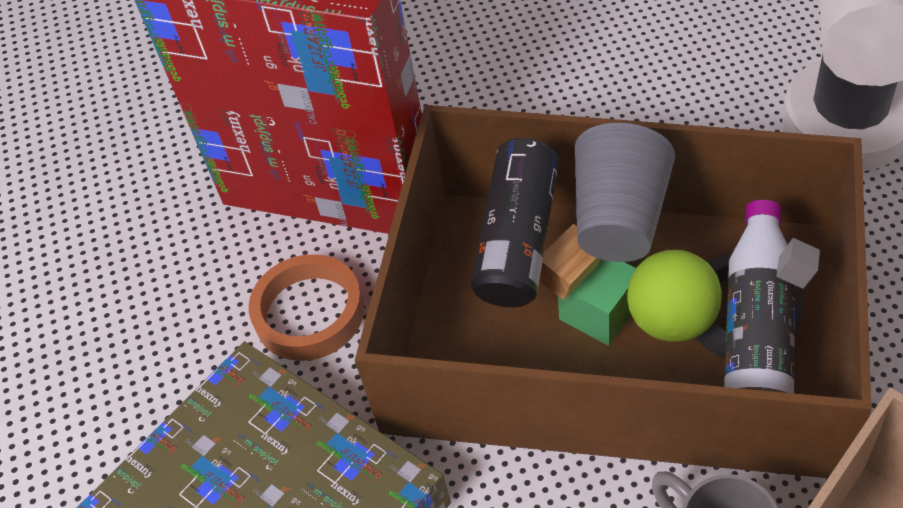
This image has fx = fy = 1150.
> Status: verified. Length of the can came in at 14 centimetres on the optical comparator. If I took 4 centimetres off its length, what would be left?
It works out to 10 centimetres.
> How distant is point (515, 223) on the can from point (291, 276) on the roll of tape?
24.9 centimetres
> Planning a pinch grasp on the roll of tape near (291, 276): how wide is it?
9.5 centimetres wide.
